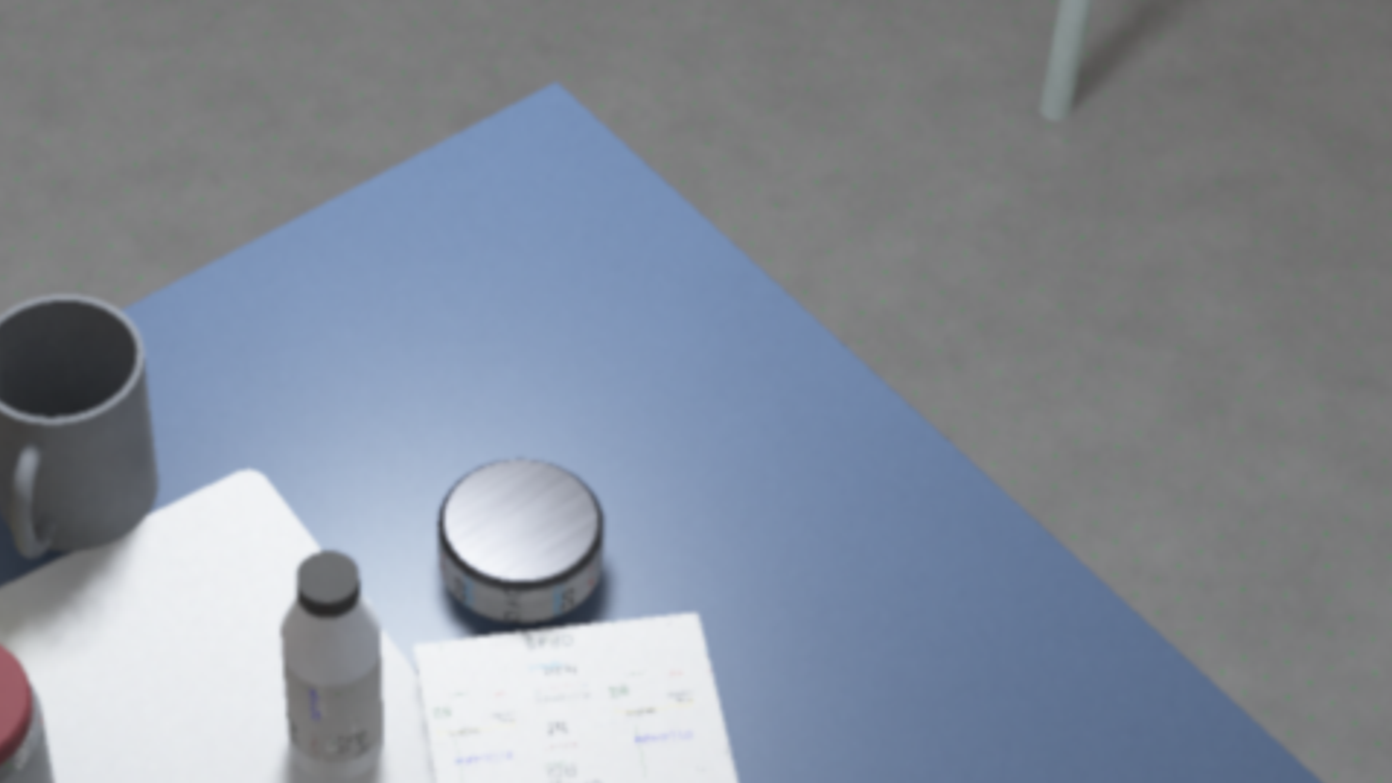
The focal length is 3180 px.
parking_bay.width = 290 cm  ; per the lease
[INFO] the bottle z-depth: 148 cm
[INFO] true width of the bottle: 4 cm
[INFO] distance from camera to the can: 160 cm
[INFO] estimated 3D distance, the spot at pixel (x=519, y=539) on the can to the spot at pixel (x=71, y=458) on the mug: 23 cm
